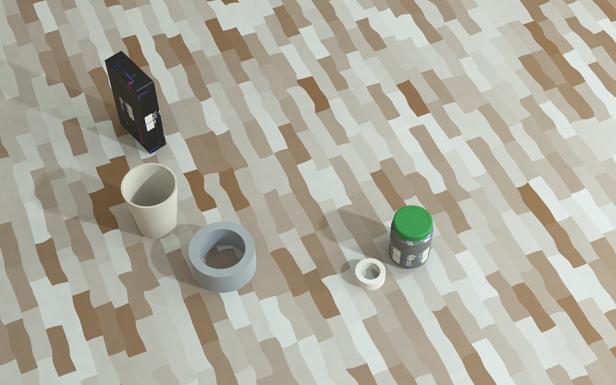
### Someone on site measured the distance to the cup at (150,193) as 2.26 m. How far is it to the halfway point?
1.13 m.

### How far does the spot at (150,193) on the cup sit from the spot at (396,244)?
About 0.58 m.

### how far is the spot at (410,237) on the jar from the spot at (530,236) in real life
About 0.33 m.

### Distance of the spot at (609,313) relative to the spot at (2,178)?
About 1.44 m.

